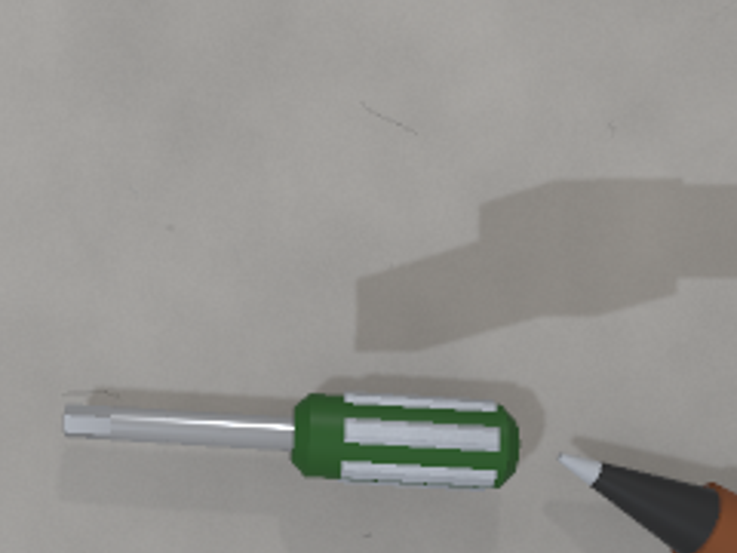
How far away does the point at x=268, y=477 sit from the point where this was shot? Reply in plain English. About 9.6 inches.
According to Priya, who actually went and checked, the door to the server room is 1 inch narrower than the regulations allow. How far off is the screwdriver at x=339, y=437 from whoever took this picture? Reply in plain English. Roughly 8.9 inches.
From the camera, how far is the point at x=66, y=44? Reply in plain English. It's about 9.2 inches away.
